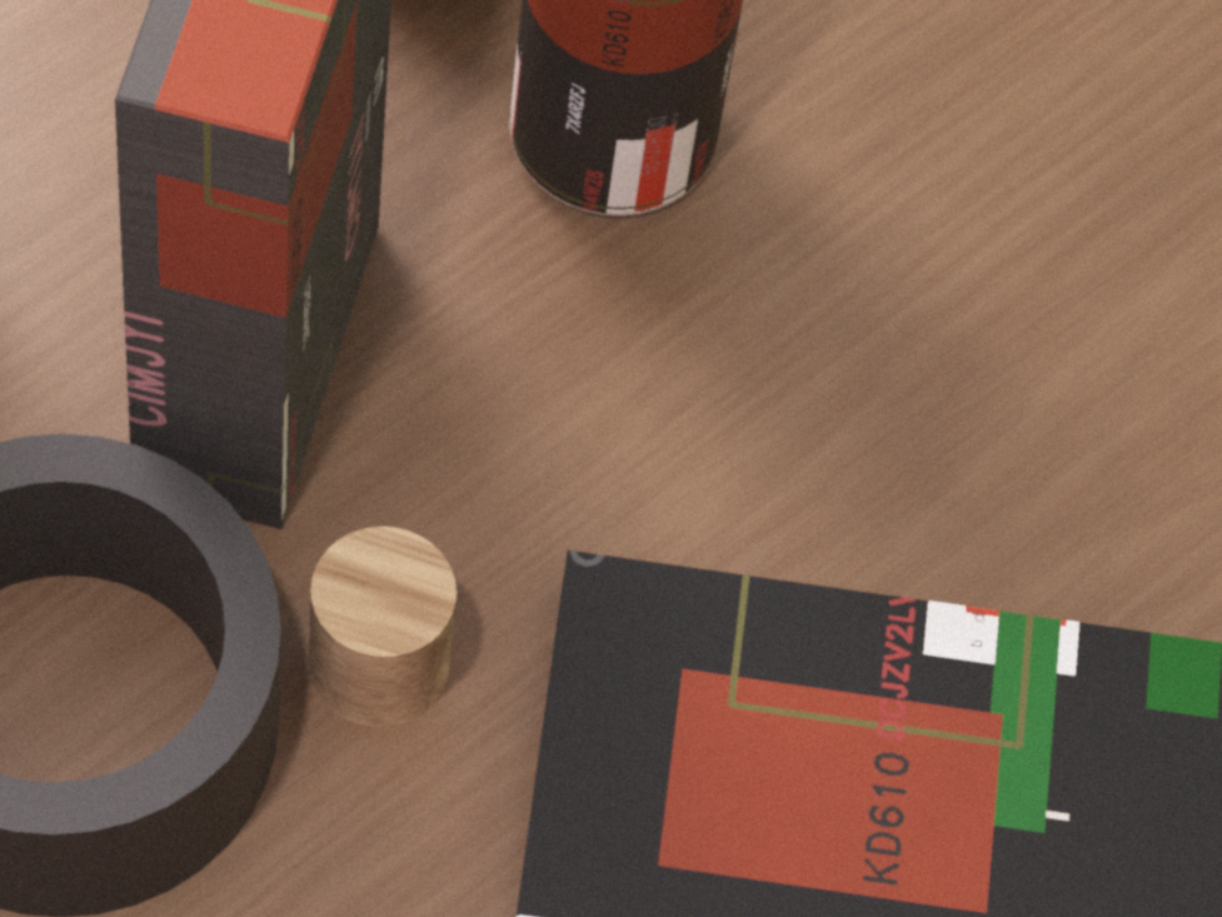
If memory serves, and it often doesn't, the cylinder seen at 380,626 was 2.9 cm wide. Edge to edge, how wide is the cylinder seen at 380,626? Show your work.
Depth ≈ 98.9 cm
Edges: (310, 620), (451, 633)
Apparent span = sqrt((451 - 310)^2 + (633 - 620)^2) = 142 px
Focal length ≈ 4300 px
Physical span = depth * apparent span / focal length = 98.9 * 142 / 4300 = 3.3 cm
